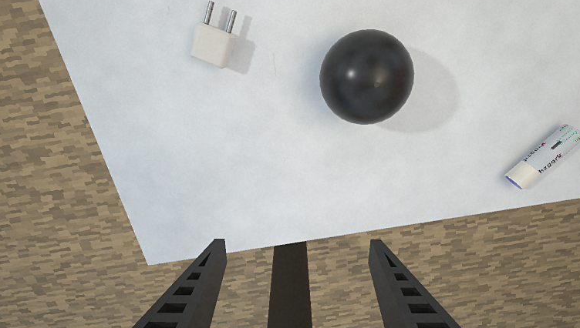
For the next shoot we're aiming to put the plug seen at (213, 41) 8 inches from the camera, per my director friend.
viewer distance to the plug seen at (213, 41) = 10.3 inches.
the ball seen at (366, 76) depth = 8.7 inches.
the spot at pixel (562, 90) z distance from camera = 11.6 inches.
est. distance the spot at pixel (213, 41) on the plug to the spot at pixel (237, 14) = 1.4 inches.
